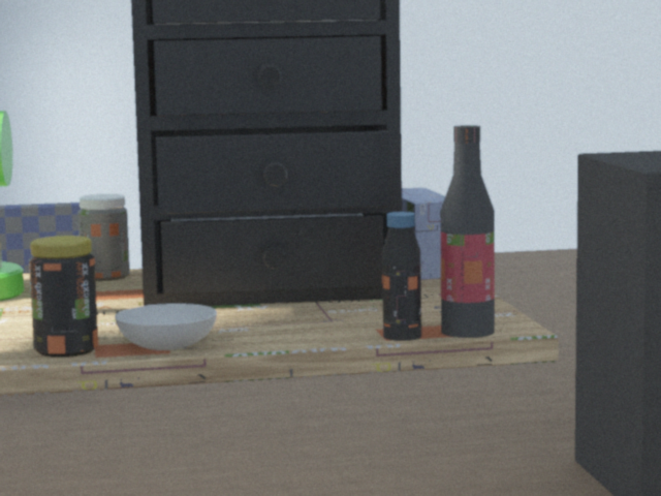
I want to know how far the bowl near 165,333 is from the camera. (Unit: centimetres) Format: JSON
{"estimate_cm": 151}

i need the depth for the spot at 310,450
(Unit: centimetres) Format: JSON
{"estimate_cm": 365}

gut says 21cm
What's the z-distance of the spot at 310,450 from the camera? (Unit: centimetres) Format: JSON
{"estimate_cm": 365}

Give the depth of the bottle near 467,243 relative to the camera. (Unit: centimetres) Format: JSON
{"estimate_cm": 156}

